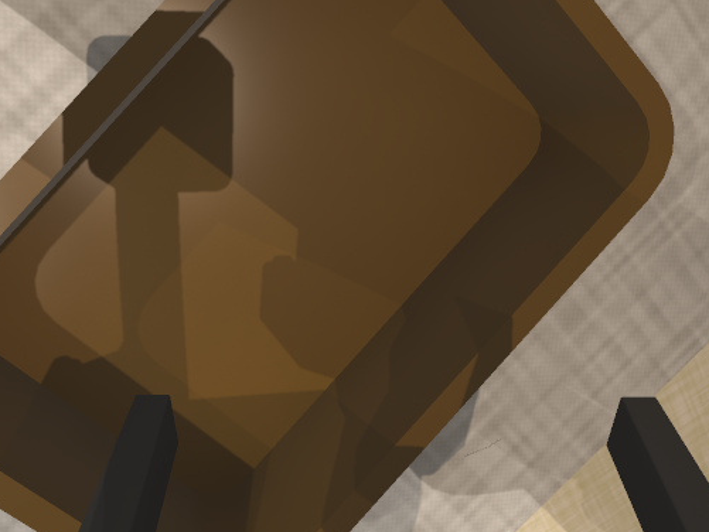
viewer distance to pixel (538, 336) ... 259 mm
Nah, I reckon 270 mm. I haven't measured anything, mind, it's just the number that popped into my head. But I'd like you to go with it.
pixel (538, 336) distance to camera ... 259 mm
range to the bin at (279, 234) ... 220 mm
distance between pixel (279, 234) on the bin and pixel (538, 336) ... 107 mm
